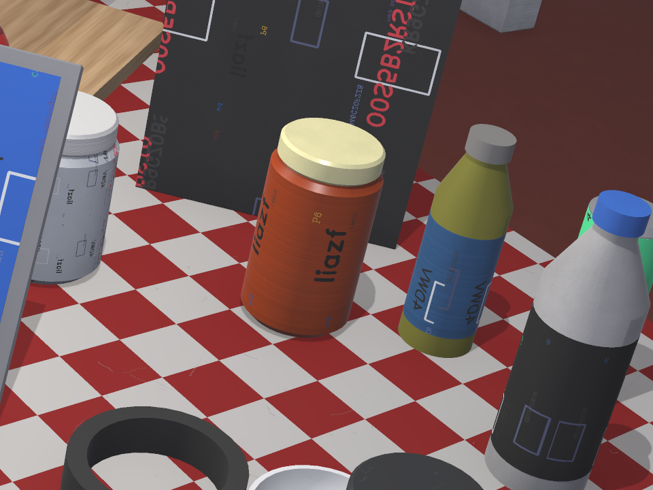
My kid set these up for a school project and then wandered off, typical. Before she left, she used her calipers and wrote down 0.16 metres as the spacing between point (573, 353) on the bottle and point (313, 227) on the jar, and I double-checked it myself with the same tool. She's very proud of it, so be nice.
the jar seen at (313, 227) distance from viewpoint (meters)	0.83
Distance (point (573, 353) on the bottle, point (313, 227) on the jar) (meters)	0.16
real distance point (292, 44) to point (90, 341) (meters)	0.22
